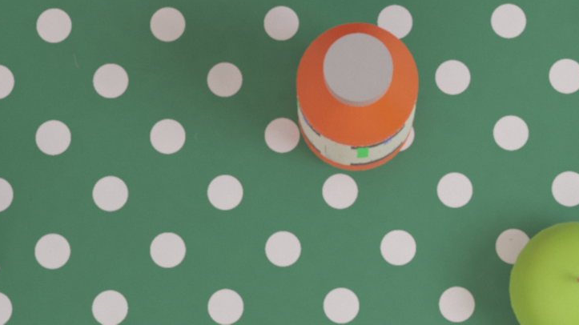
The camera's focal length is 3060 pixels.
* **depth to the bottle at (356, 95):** 1.32 m.
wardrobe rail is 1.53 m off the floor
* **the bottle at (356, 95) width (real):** 0.05 m.
